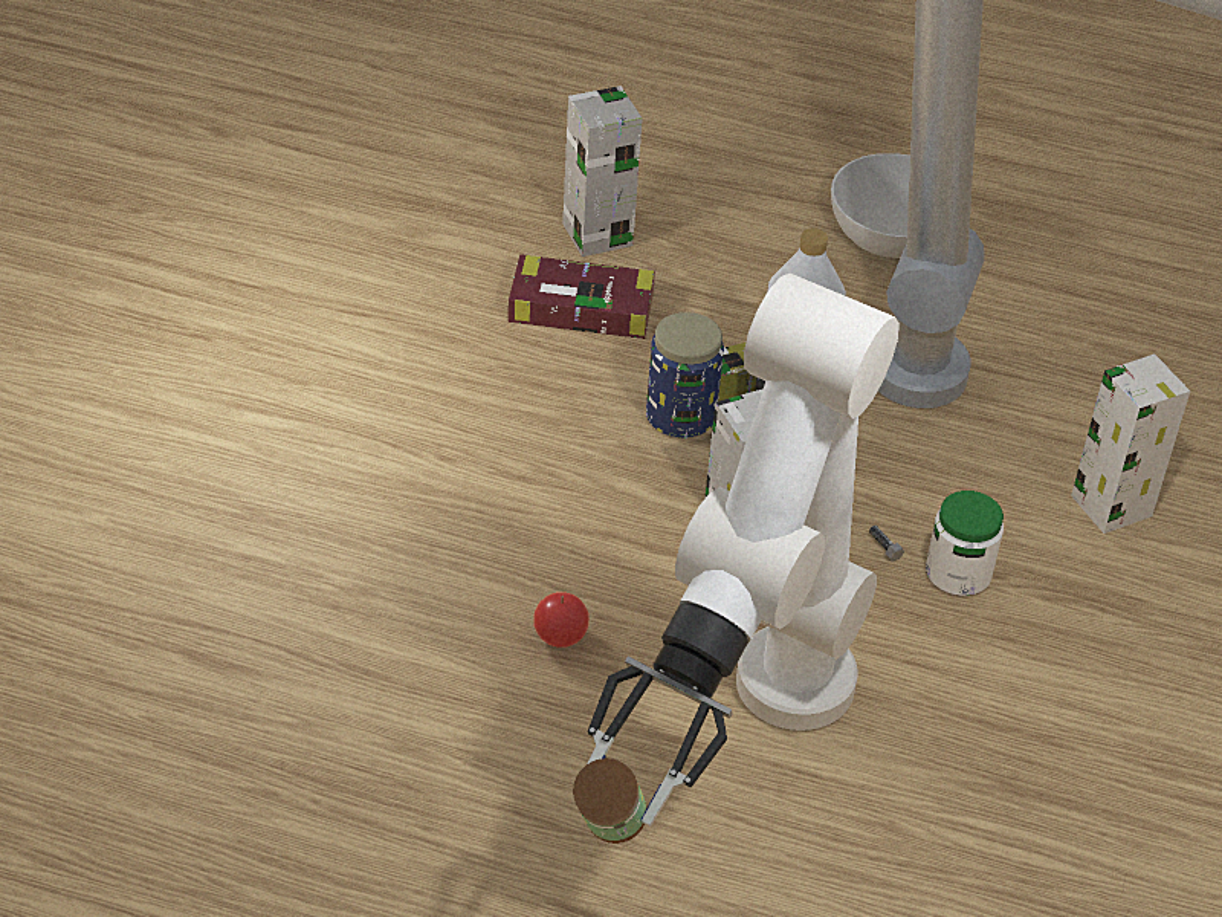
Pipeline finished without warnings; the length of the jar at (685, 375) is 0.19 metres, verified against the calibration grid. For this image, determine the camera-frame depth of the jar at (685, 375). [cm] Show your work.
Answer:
Real size = 19.0 cm (from the question)
Edges: (680, 436), (690, 312)
Apparent size = √((690 - 680)² + (436 - 312)²) = 124 px
Focal length ≈ 2360 px
Depth = focal length · real size / apparent size = 2360 · 19.0 / 124 = 361.6 cm
